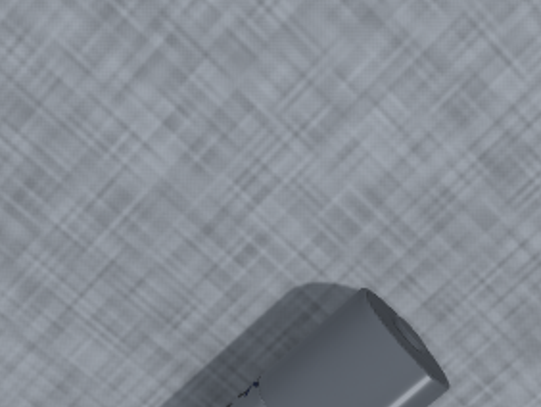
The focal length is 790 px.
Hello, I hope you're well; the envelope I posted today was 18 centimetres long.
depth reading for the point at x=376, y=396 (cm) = 14
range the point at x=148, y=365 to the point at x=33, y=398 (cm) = 3
